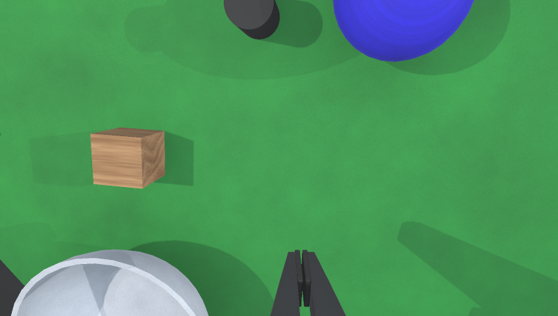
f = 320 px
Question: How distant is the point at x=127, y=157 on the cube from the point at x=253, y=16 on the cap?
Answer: 9.4 cm.

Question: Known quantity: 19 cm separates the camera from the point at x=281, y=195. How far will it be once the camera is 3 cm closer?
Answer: 16 cm.

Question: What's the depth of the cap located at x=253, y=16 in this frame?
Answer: 14.1 cm.

